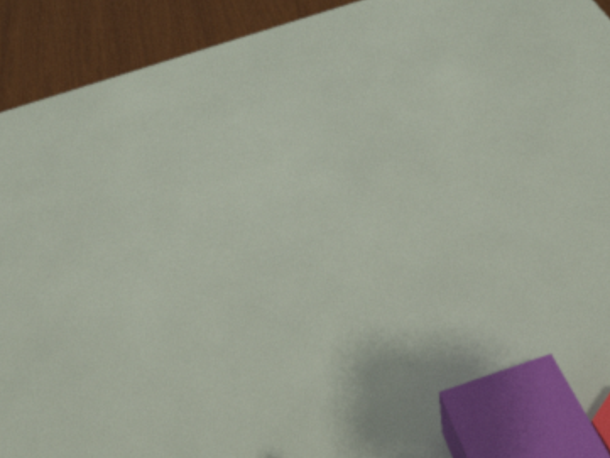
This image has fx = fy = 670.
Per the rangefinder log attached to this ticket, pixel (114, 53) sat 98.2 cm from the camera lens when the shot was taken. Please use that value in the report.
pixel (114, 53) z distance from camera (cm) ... 98.2
